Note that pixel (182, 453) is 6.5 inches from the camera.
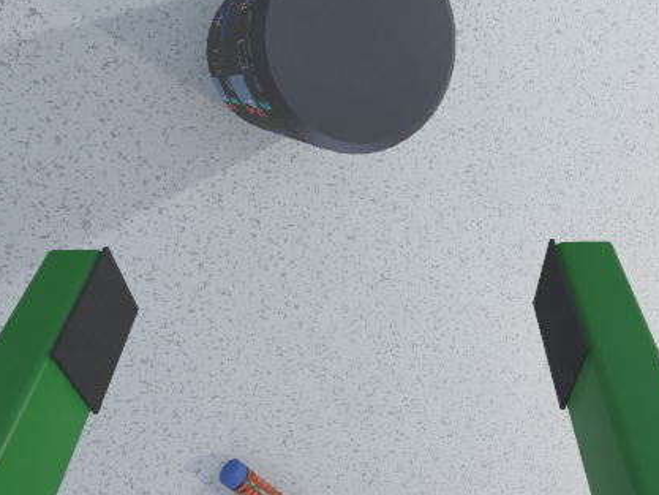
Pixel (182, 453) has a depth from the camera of 6.5 inches.
